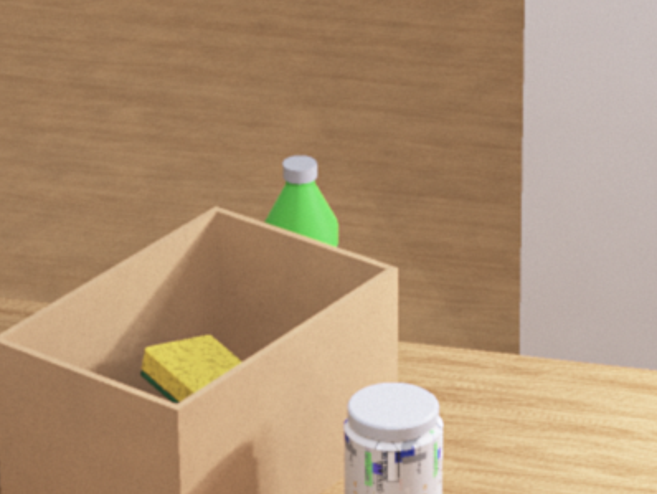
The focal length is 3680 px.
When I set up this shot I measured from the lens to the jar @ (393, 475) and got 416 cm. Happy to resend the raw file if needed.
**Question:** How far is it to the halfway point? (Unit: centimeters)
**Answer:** 208

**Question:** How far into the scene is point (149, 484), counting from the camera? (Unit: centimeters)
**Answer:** 416

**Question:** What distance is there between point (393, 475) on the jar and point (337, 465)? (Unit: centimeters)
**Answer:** 23

